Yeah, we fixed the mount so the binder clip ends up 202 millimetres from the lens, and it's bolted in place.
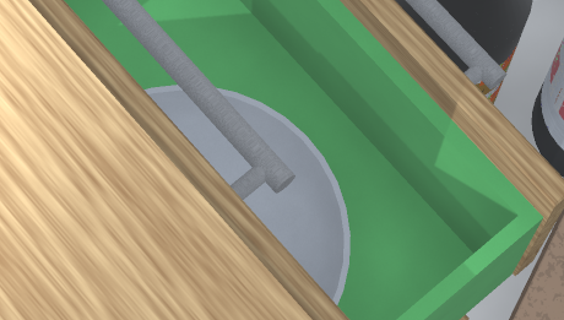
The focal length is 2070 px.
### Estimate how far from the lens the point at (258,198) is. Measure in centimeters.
Estimated at 102.1 centimetres.

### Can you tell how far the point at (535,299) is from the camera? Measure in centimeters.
The depth is 119.7 centimetres.

